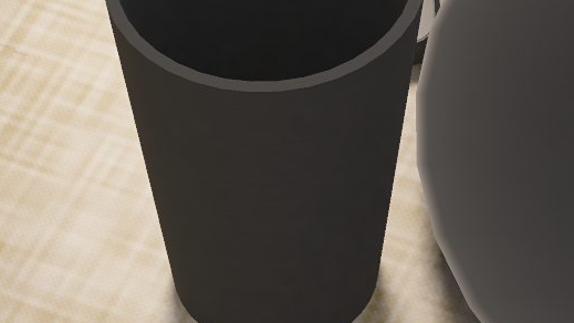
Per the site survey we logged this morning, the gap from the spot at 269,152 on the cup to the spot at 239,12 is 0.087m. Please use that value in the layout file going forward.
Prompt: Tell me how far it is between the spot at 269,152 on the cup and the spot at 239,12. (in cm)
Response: 8.7 cm

